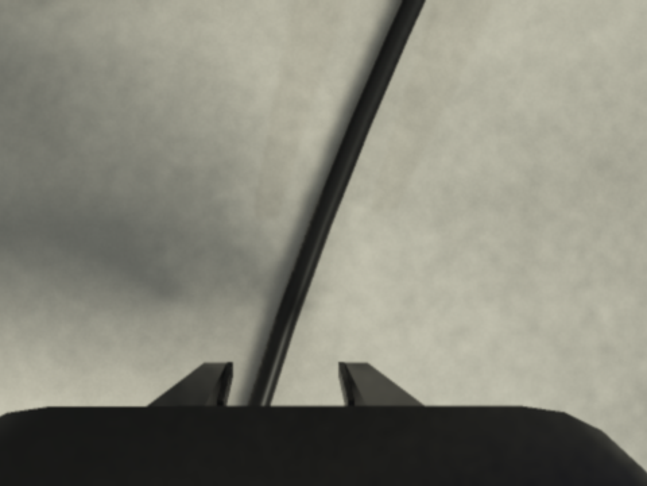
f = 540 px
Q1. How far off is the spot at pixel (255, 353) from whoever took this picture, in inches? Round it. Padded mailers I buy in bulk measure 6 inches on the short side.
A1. approximately 7 inches

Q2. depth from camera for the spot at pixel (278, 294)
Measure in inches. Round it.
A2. approximately 7 inches

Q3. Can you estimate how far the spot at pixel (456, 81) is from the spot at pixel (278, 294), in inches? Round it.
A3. approximately 3 inches

